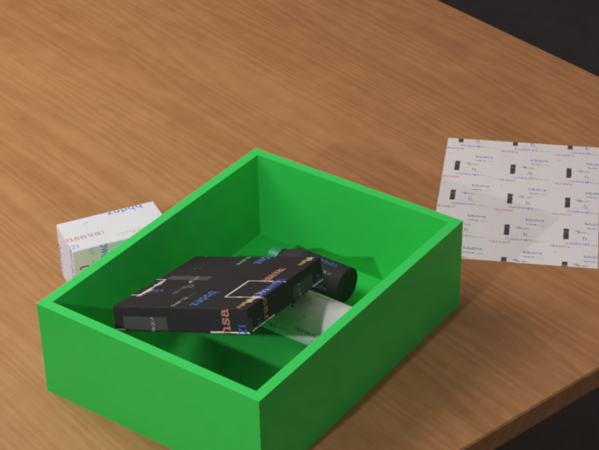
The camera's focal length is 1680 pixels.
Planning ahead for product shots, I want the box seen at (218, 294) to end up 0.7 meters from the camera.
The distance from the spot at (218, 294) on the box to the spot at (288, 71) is 0.8 meters.
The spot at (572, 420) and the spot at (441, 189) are 0.9 meters apart.
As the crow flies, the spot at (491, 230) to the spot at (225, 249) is 0.3 meters.
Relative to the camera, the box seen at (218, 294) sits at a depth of 1.8 meters.
